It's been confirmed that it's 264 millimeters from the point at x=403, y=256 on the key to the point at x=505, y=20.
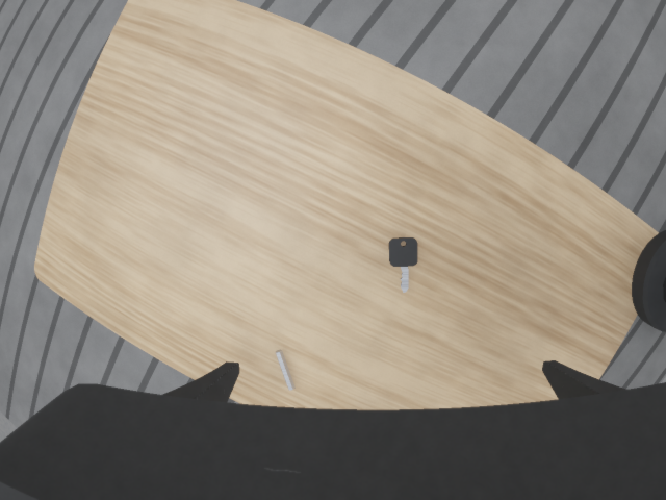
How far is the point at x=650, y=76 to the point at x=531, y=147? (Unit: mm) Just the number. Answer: 191
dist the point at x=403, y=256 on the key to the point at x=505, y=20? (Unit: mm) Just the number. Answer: 264
